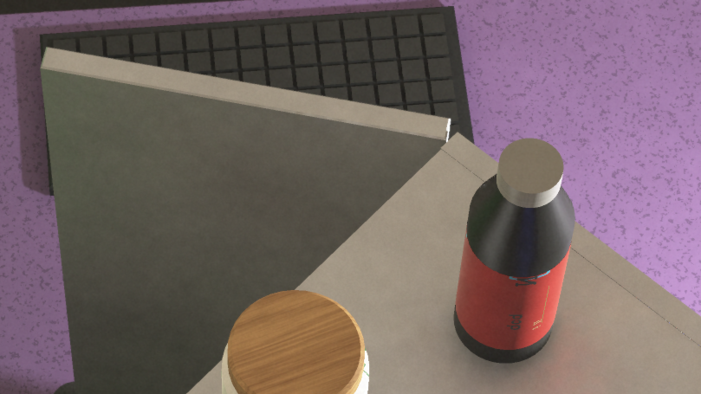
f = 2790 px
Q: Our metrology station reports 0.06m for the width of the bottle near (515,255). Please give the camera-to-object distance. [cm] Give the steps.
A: Real size ≈ 6.0 cm (given)
Endpoints: (464, 242), (566, 258)
Apparent size = √((566 - 464)² + (258 - 242)²) = 103 px
Depth = focal length · real size / apparent size = 2790 · 6.0 / 103 = 162.5 cm
